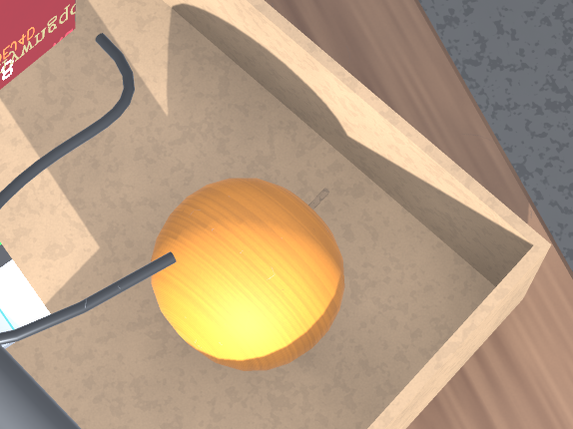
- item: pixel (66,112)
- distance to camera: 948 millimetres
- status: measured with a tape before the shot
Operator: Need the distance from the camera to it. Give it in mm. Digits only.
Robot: 948
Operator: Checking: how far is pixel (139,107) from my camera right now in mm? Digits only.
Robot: 949
